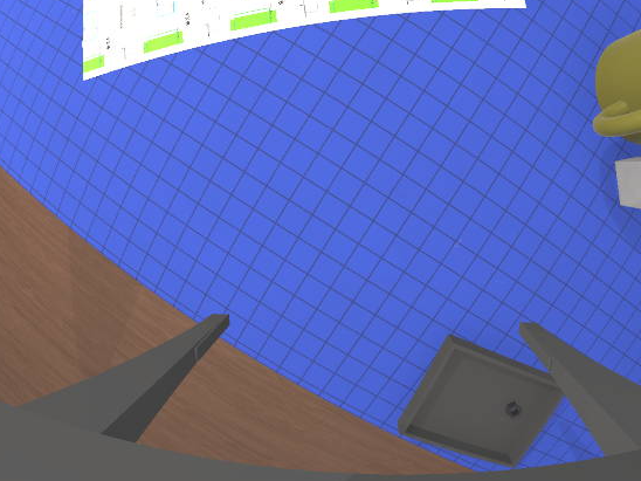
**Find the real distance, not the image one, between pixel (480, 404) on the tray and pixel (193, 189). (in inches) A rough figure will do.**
about 9 inches

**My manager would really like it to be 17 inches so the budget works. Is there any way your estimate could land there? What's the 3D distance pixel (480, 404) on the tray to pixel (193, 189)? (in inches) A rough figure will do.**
about 9 inches

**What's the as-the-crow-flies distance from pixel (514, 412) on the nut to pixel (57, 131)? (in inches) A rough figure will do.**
about 15 inches

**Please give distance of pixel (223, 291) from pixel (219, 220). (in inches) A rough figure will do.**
about 2 inches

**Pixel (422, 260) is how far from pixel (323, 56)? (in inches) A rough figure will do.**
about 5 inches

